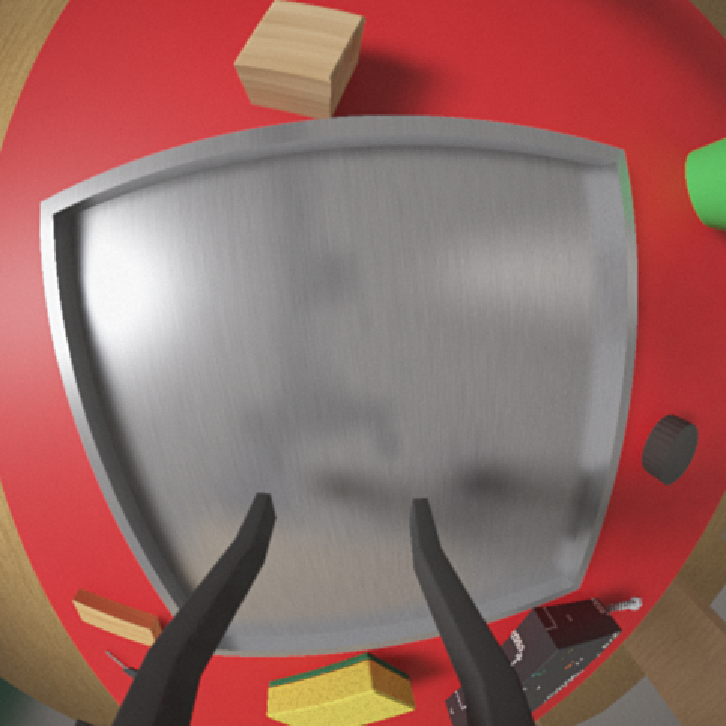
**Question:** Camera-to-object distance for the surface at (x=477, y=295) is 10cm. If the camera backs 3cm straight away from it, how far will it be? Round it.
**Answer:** 13cm

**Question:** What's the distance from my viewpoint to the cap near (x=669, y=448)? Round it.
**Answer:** 11cm

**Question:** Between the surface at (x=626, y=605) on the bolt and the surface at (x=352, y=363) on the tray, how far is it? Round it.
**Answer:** 26cm

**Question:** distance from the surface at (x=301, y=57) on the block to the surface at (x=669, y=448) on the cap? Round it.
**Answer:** 19cm

